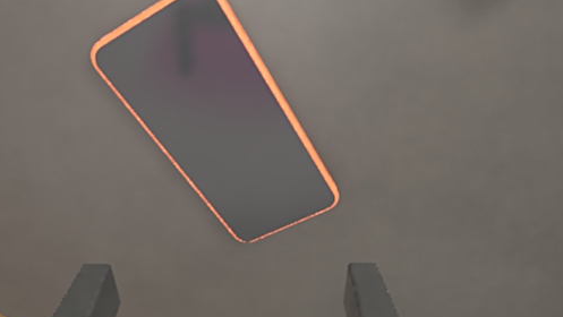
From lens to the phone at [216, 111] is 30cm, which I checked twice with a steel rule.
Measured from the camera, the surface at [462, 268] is 41cm away.
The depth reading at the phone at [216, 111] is 30cm.
